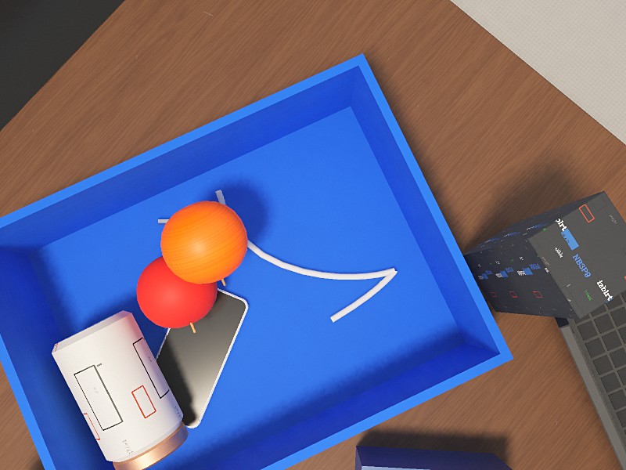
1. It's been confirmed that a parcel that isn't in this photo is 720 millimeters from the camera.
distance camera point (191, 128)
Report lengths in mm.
655
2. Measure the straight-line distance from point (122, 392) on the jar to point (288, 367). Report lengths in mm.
171
